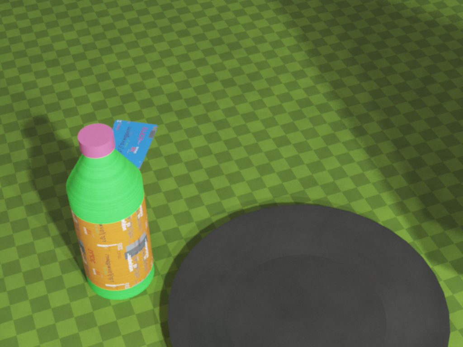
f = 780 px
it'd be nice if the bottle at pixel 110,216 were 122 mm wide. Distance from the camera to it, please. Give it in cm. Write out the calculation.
Physical size ≈ 6.6 cm
Edges: (73, 219), (145, 203)
Apparent size = √((145 − 73)² + (219 − 203)²) = 74 px
Depth = focal length × physical size / apparent size = 780 × 6.6 / 74 = 69.6 cm
